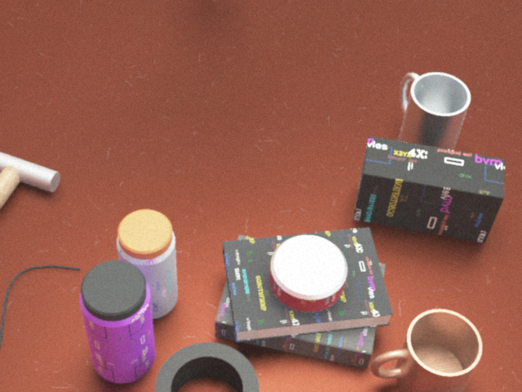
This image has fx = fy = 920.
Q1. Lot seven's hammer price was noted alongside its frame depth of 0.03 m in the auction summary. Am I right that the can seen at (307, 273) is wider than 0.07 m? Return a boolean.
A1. True

